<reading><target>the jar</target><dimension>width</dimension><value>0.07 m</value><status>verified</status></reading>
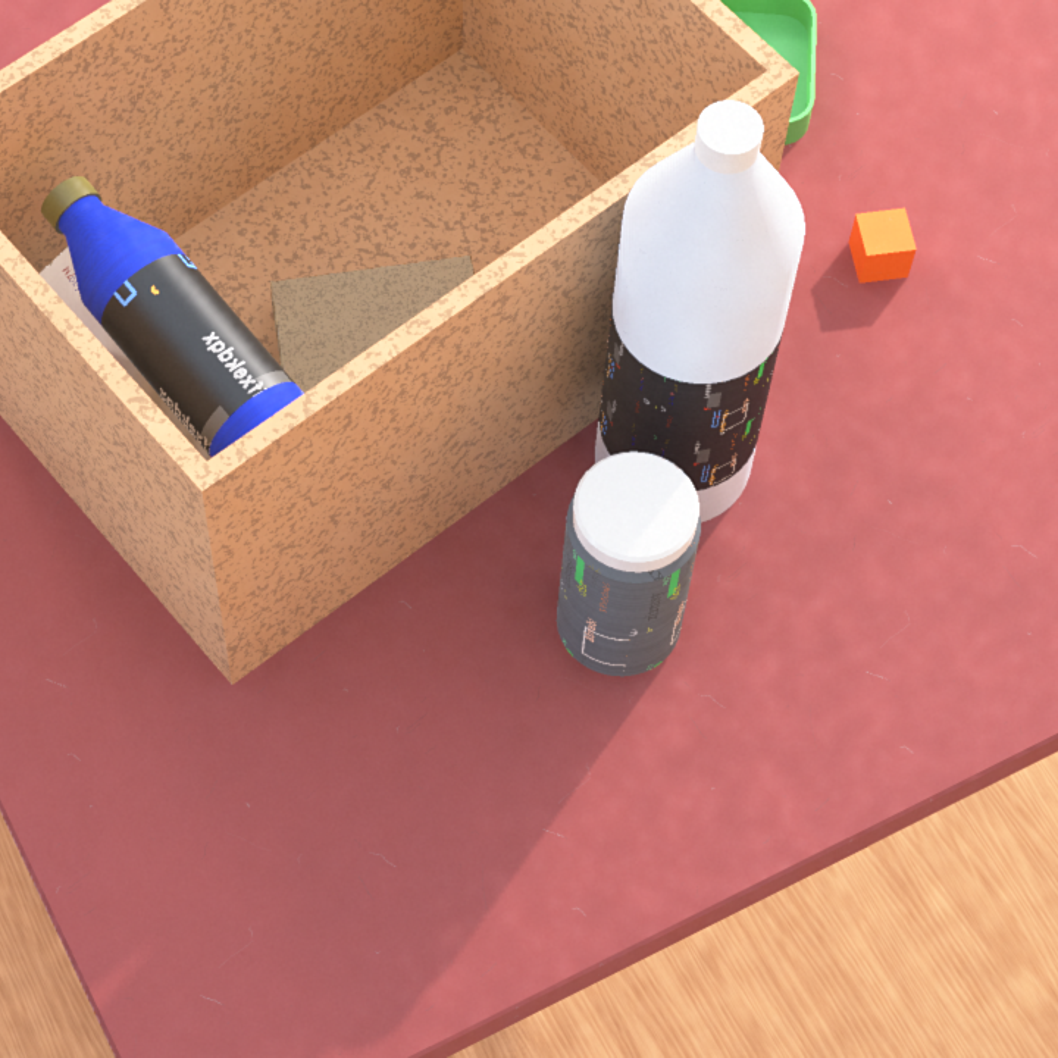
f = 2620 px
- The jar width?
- 0.07 m
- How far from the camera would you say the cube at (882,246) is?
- approximately 1.6 m
